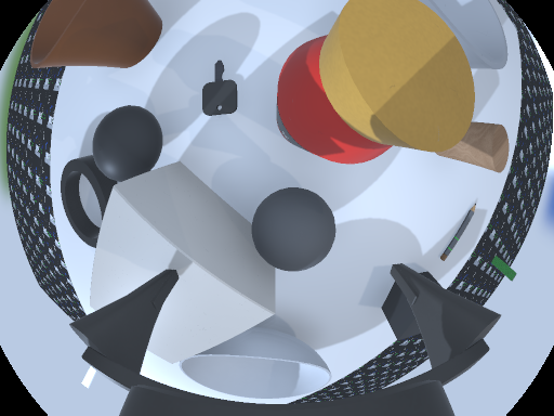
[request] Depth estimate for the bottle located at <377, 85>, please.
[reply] 2 cm
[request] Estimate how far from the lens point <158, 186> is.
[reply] 9.6 cm
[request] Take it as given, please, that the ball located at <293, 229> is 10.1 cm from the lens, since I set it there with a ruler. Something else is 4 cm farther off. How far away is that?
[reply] 14.1 cm
